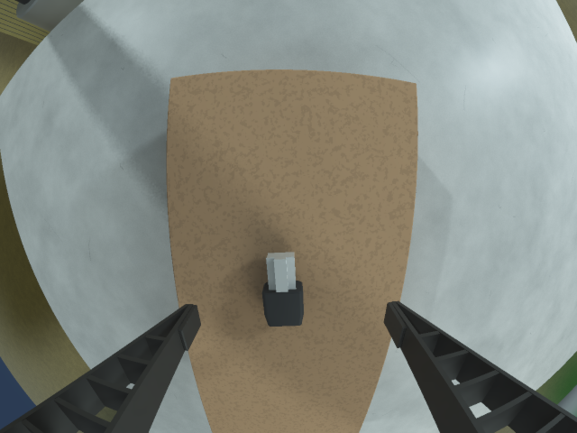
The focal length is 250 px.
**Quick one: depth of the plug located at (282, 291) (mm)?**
103

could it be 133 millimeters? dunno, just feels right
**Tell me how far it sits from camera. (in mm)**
103

